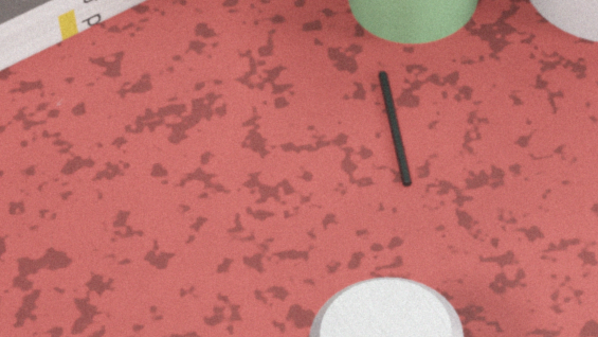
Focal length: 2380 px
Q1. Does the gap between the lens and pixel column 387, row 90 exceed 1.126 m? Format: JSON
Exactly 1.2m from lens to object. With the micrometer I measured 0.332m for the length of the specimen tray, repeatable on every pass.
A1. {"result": true}

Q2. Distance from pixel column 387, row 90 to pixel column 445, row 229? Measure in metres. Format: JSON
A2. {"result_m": 0.091}

